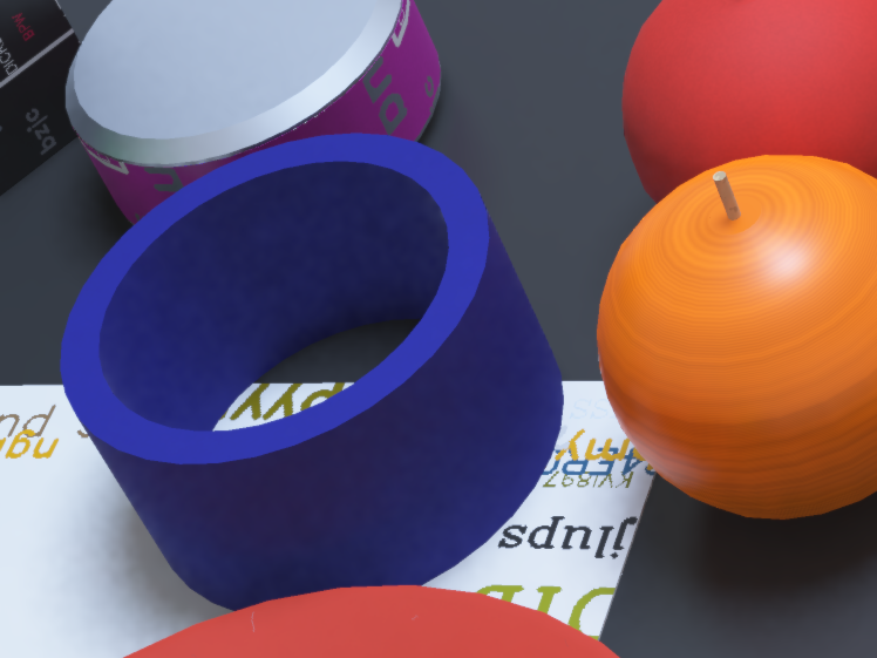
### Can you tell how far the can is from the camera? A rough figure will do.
about 70 cm

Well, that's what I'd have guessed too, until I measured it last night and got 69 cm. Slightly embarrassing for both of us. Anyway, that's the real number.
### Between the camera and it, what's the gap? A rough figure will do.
69 cm

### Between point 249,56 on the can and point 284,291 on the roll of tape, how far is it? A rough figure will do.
about 6 cm

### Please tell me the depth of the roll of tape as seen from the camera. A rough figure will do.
about 66 cm

